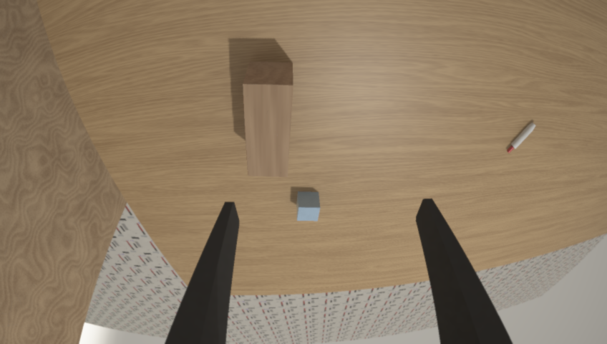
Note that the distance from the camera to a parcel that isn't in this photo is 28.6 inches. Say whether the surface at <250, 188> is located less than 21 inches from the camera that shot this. yes
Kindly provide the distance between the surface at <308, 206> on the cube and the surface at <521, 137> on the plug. 11.2 inches
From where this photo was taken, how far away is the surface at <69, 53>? 8.3 inches
